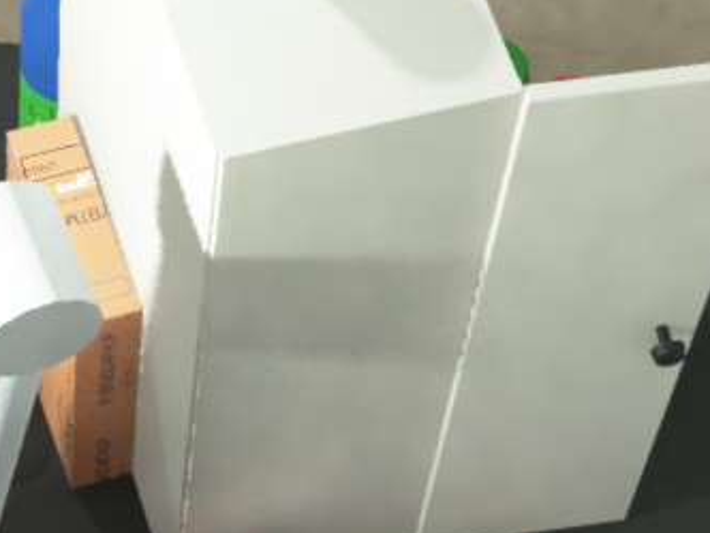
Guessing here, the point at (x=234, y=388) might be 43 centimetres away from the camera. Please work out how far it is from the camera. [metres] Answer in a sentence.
The depth is 2.38 m.
